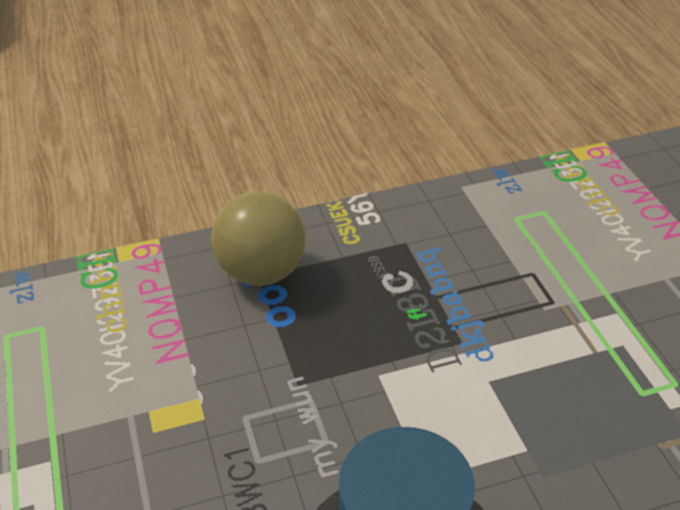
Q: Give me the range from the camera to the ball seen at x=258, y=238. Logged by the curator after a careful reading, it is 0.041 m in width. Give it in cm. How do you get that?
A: Actual span = 4.1 cm, as given
Edges: (225, 205), (291, 271)
Span in pixels = √((291 − 225)² + (271 − 205)²) = 93 px
Focal length ≈ 900 px
Depth = focal length × actual span ÷ span in pixels = 900 × 4.1 ÷ 93 = 39.7 cm
